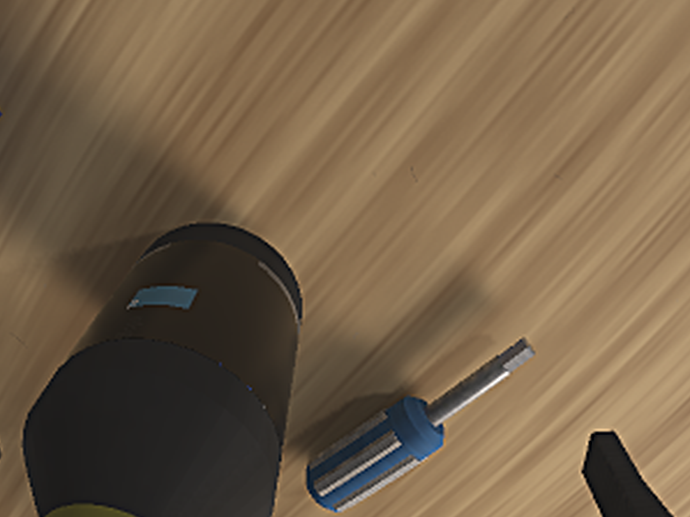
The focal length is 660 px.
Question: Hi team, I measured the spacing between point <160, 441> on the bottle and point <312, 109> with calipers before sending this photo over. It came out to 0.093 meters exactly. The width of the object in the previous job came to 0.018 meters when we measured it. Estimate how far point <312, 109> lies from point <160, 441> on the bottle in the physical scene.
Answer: 0.093 meters

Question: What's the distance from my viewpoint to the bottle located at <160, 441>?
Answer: 0.099 meters

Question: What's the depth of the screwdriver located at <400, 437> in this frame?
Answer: 0.178 meters

